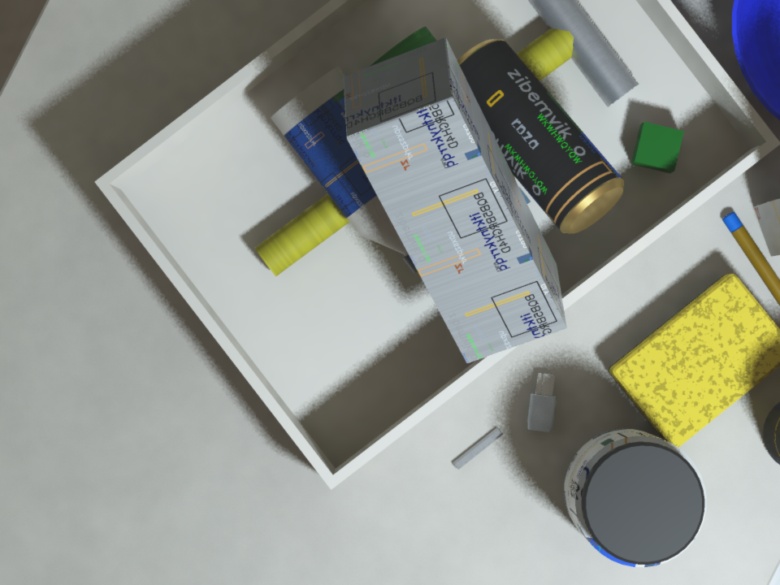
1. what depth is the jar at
about 1.6 metres
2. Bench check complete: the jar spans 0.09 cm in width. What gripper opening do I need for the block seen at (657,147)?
about 0.03 metres
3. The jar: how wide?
I think there's been a mix-up: it looks like 0.09 metres, not 0.09 cm.
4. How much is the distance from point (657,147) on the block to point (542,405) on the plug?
about 0.19 metres
